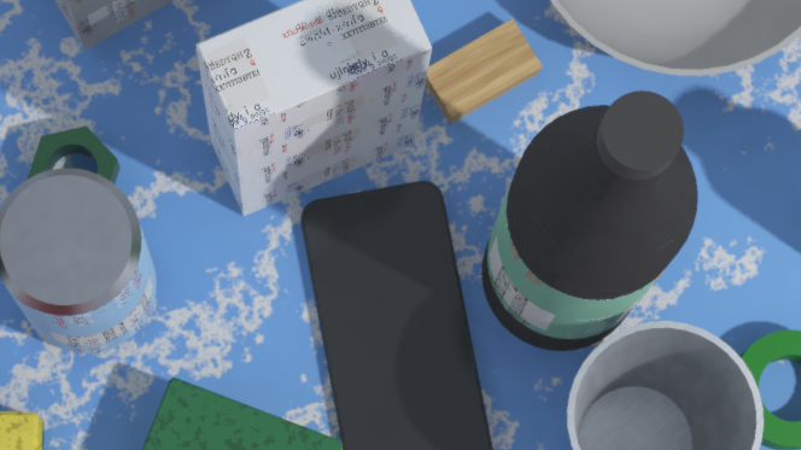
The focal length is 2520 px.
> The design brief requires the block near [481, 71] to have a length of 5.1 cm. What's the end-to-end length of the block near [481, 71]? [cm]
about 5.3 cm
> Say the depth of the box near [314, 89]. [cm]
about 105 cm
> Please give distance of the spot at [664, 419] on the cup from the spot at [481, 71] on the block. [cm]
about 18.9 cm
